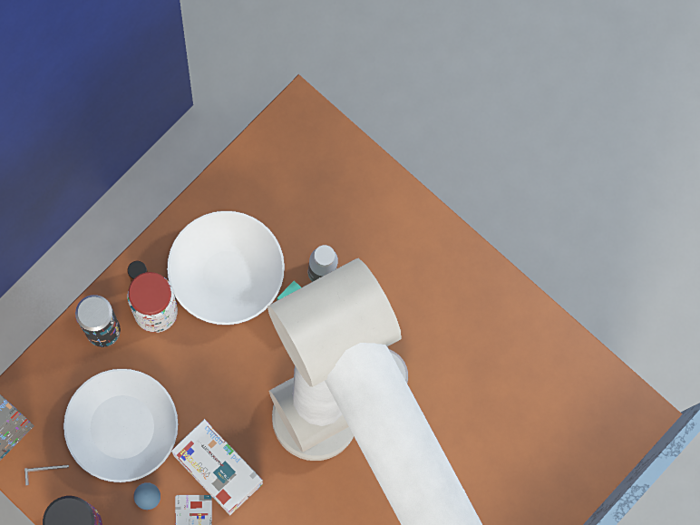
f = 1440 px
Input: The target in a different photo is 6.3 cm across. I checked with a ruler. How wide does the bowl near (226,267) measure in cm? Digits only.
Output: 17
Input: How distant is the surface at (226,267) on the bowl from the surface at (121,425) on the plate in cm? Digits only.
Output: 29
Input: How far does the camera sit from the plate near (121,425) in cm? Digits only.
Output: 217
